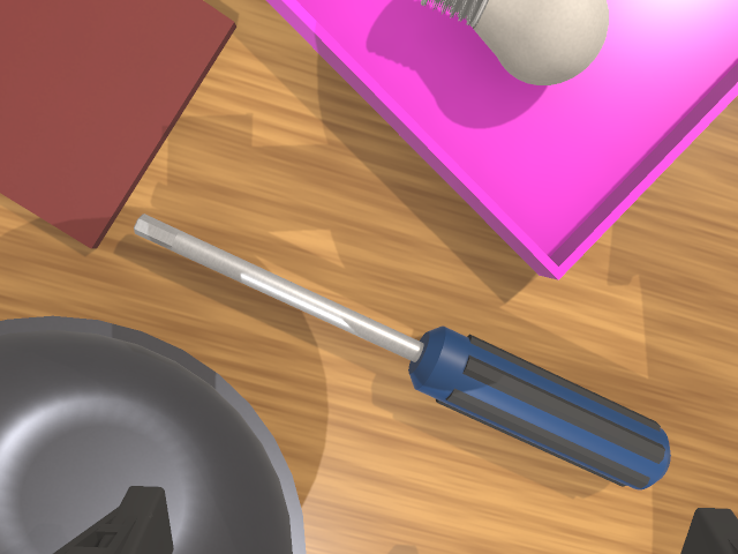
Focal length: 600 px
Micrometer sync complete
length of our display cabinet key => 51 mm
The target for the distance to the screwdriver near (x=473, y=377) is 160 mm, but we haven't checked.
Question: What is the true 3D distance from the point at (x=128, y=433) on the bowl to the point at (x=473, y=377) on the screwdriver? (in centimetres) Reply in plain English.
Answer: It's about 9 centimeters.

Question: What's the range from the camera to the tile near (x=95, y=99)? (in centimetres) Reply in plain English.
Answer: 15 centimeters from the camera.

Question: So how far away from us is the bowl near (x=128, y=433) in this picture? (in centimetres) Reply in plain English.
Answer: About 15.7 centimeters from the camera.

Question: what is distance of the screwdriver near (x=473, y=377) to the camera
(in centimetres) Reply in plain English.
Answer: The camera is 14.8 centimeters from the screwdriver near (x=473, y=377).

